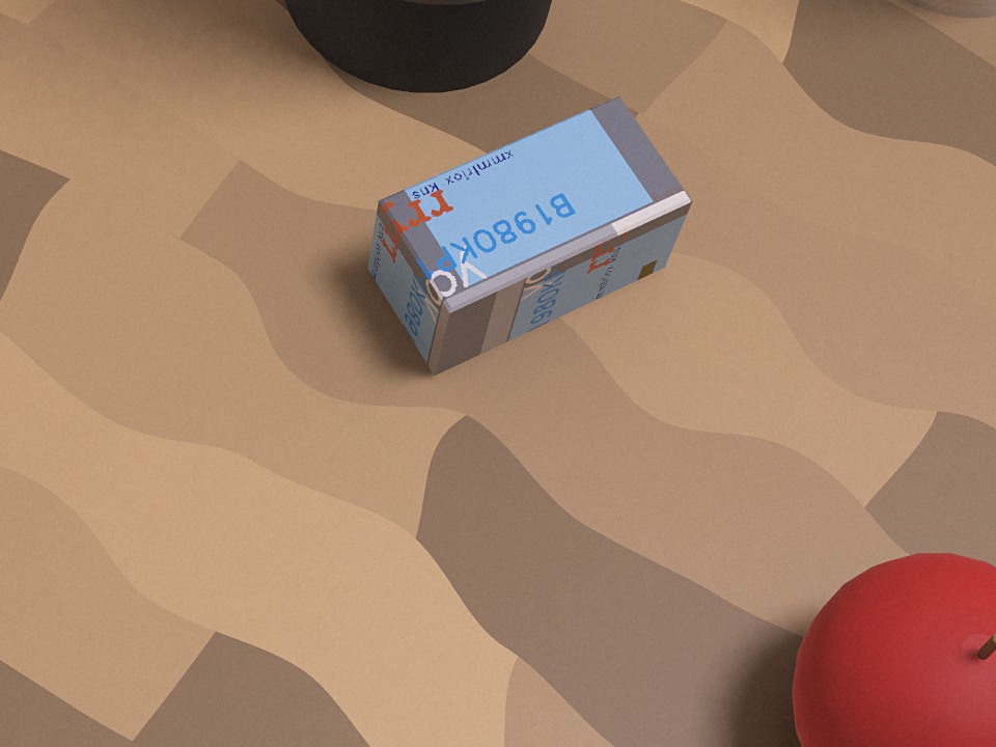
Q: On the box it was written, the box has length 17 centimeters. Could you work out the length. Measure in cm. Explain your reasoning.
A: True size ≈ 17.0 cm, as given
No estimate is needed, so the answer is 17.0 cm.
